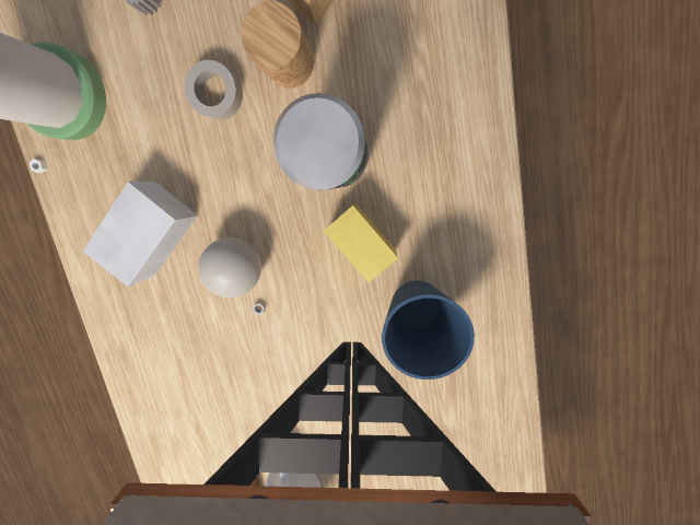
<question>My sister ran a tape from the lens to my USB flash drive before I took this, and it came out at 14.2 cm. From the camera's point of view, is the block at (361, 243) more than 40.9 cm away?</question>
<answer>No.</answer>
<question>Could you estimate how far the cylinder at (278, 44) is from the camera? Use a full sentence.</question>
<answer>The camera sees the cylinder at (278, 44) at a depth of 29.1 cm.</answer>
